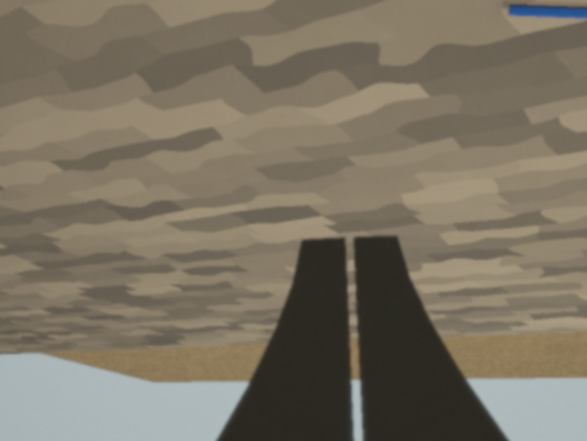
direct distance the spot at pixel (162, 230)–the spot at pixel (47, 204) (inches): 2.6
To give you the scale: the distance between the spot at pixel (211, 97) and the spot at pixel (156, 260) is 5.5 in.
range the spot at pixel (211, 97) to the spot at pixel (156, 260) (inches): 5.5
